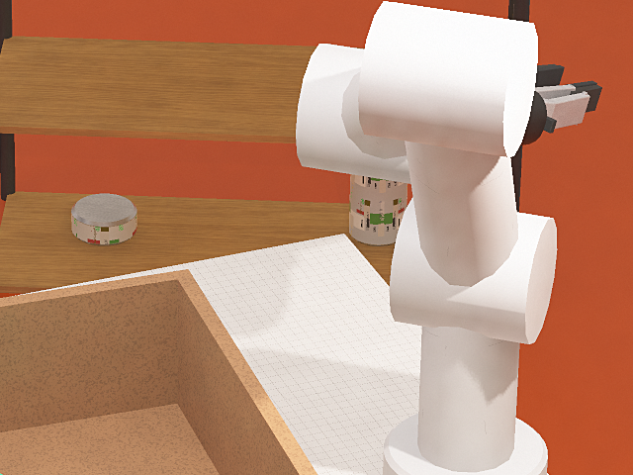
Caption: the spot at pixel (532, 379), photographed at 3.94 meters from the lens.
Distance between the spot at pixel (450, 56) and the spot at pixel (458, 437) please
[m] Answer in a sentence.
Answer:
It comes to 0.31 meters.
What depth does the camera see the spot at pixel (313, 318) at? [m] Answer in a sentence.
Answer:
That's 2.72 meters.
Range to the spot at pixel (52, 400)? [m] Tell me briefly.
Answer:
2.58 meters from the camera.
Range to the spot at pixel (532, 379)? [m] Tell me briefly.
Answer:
3.94 meters.
